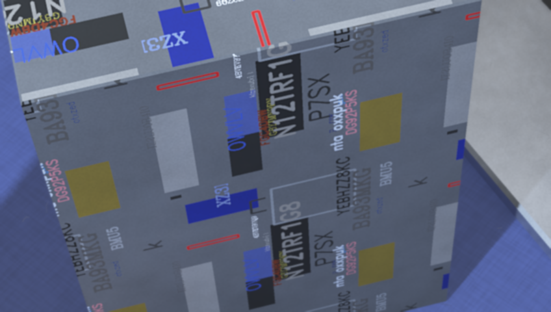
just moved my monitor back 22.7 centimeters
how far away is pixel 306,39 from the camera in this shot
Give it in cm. 48.3
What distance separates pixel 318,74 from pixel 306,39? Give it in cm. 2.1
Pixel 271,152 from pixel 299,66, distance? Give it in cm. 5
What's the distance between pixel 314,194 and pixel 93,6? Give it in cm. 12.3
